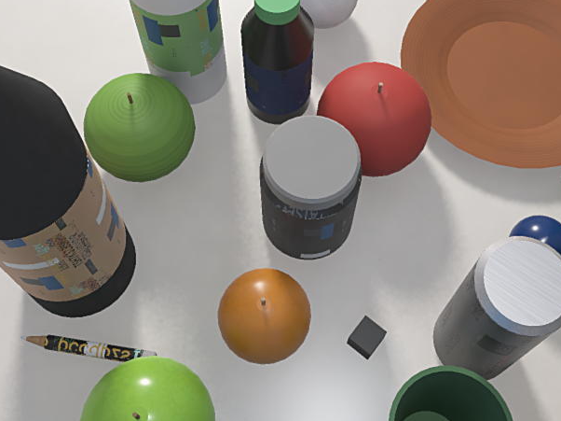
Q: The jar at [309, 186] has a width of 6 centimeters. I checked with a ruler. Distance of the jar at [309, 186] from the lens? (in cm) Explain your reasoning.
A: Real size = 6.0 cm (your figure)
Opposite edges: (261, 190), (360, 184)
Apparent size = sqrt((360 - 261)^2 + (190 - 184)^2) = 99 px
Focal length: about 760 px
Depth = focal length * real size / apparent size = 760 * 6.0 / 99 = 46.1 cm
